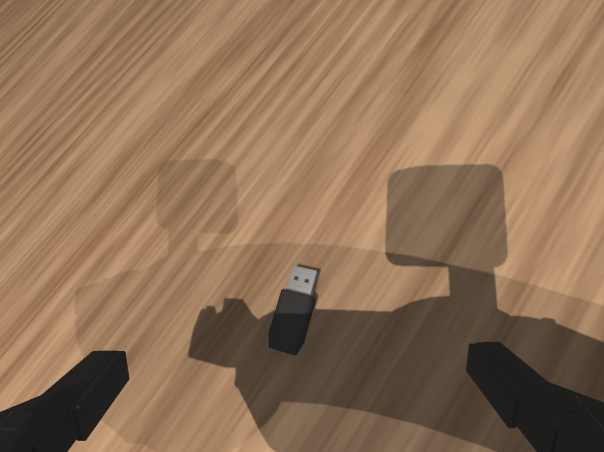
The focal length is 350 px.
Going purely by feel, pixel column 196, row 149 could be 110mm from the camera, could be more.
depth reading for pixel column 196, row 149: 212mm
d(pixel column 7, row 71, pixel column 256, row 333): 308mm
